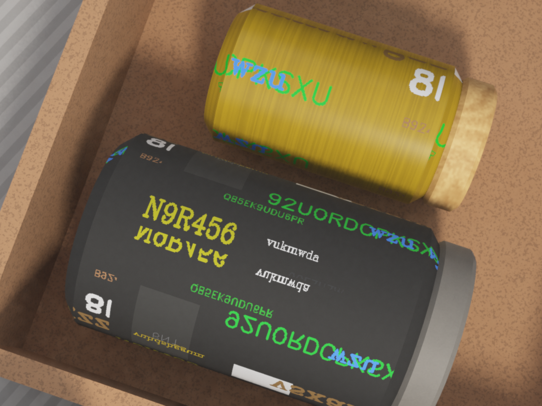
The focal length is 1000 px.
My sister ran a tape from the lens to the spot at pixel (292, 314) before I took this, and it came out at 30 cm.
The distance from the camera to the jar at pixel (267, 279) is 30 cm.
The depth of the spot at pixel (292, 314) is 30 cm.
